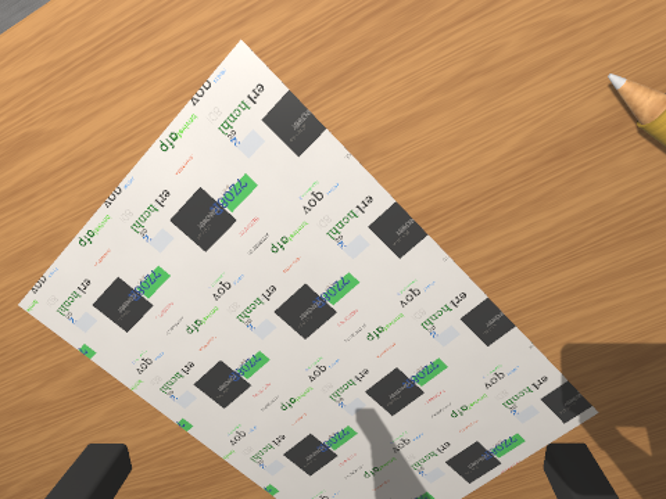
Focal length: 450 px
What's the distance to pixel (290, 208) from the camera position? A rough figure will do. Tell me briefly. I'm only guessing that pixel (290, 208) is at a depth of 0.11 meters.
The z-distance from the camera to pixel (290, 208) is 0.25 meters.

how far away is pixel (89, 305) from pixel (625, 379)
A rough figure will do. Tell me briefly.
The straight-line distance between pixel (625, 379) and pixel (89, 305) is 0.33 meters.

